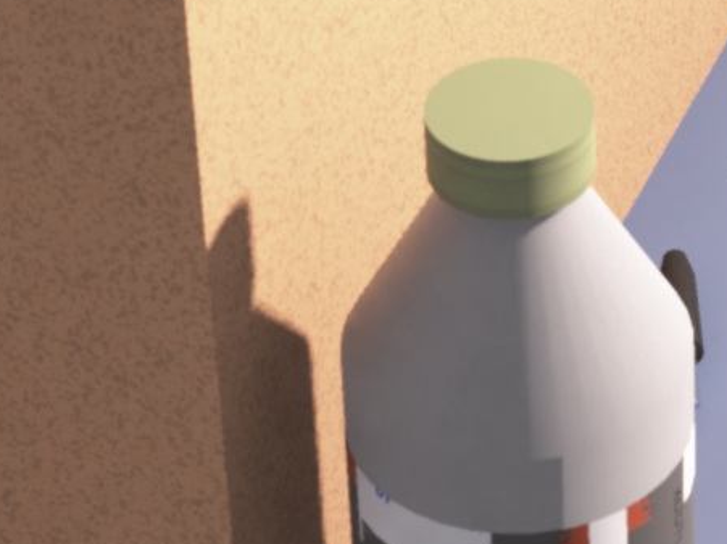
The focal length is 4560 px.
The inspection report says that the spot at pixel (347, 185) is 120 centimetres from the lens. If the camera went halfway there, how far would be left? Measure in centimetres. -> 60cm.
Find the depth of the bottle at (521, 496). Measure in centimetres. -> 112cm.
